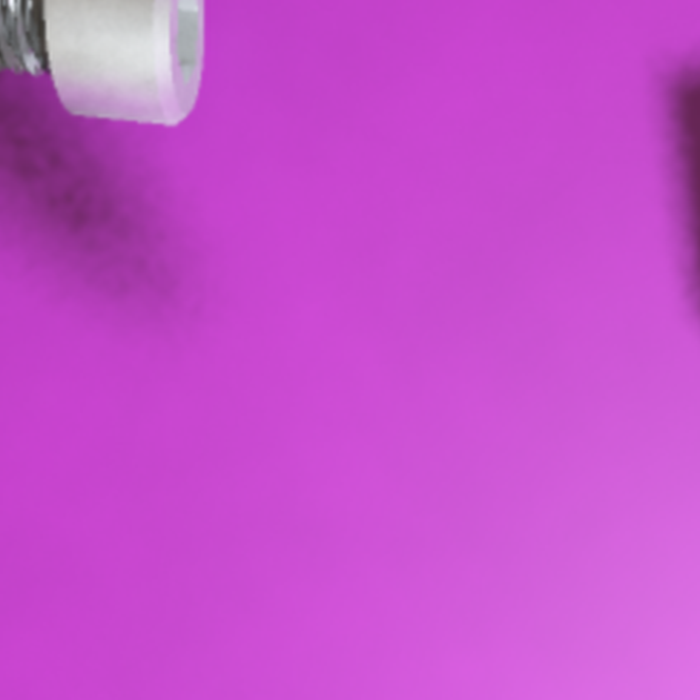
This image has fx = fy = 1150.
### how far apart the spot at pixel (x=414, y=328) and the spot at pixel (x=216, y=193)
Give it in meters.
0.044 m

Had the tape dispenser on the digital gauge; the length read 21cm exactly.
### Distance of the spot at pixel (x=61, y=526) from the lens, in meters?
0.231 m

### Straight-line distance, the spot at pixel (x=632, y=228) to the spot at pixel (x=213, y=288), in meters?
0.08 m

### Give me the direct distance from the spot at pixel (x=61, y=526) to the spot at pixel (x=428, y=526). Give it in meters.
0.072 m

